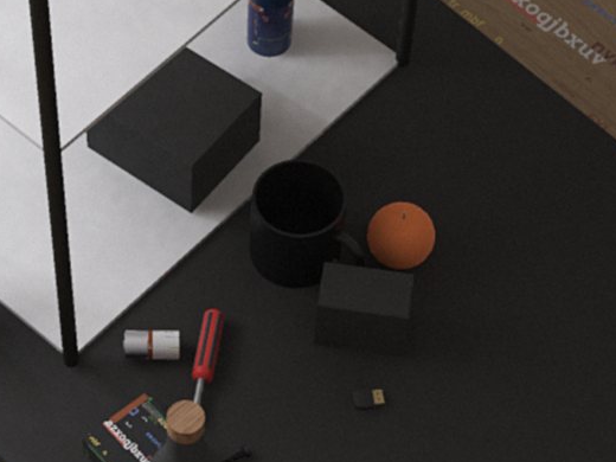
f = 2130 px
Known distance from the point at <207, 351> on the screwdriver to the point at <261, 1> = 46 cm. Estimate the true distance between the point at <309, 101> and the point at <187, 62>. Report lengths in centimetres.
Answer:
18 cm
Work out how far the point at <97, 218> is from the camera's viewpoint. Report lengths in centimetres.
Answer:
258 cm
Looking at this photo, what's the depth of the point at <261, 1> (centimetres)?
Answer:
264 cm
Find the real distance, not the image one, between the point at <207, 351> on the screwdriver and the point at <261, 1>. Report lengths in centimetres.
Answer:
46 cm
